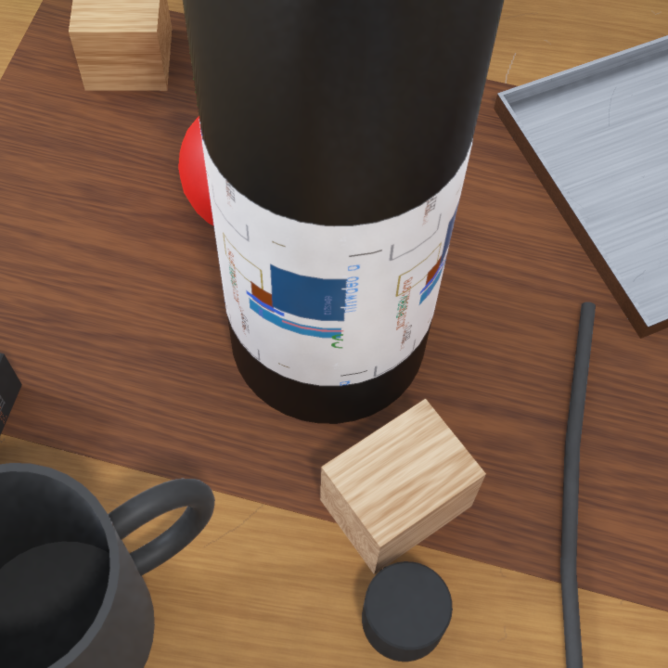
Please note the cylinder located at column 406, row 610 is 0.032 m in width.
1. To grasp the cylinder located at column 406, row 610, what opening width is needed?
0.032 m
